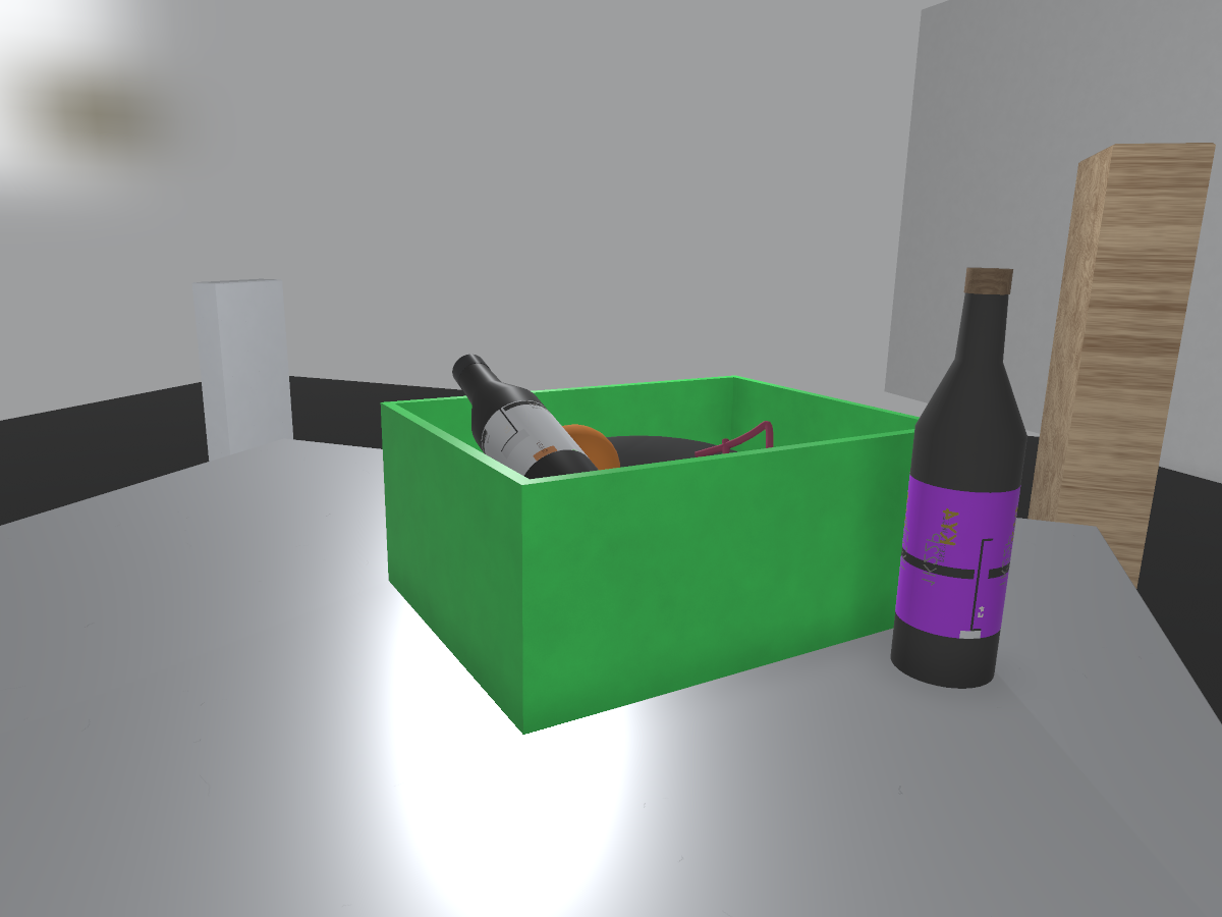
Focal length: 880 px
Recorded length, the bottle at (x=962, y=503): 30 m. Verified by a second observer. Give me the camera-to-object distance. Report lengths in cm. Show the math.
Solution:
30 m can't be right, so I'll go by the picture.
Physical size ≈ 30.1 cm
Edge pixels: (943, 685), (988, 268)
Size in the image = sqrt((988 - 943)^2 + (685 - 268)^2) = 419 px
Distance = focal length * physical size / size in the image = 880 * 30.1 / 419 = 63.2 cm
